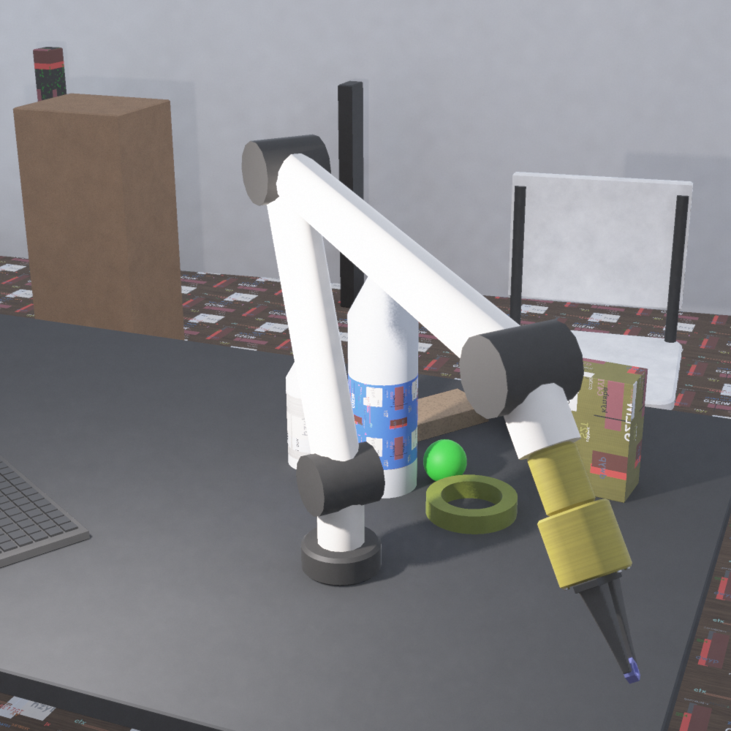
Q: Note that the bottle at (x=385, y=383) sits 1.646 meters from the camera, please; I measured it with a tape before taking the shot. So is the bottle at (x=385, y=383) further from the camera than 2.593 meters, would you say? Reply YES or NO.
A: NO
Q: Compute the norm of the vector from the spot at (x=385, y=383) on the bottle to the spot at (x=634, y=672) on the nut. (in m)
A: It comes to 0.68 meters.
